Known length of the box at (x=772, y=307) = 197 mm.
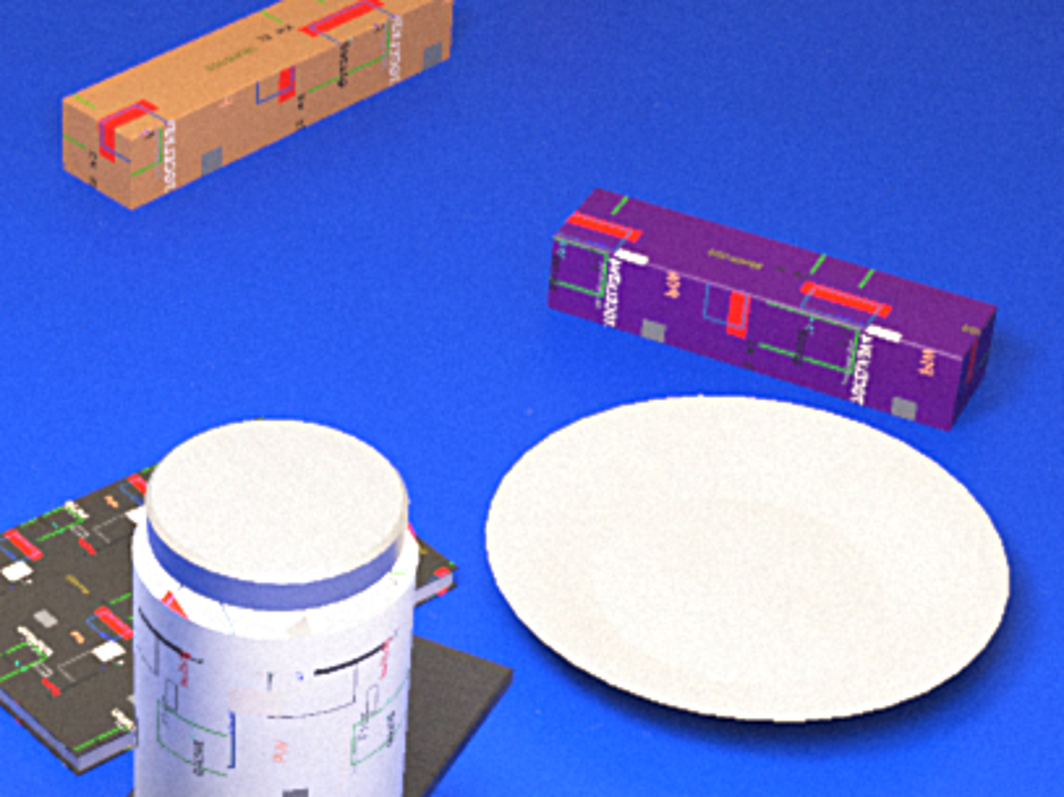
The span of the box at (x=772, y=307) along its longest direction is 197 mm.
